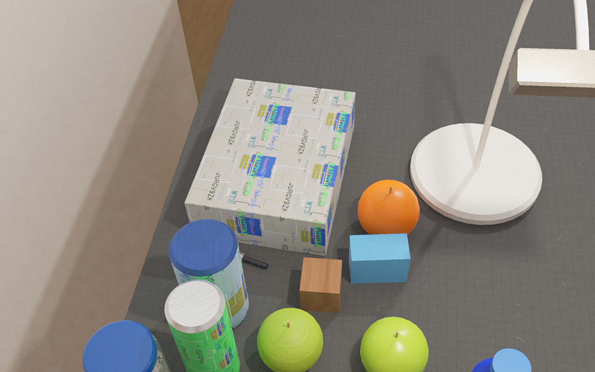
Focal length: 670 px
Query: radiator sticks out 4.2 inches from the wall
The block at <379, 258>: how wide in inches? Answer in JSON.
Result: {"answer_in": 2.6}
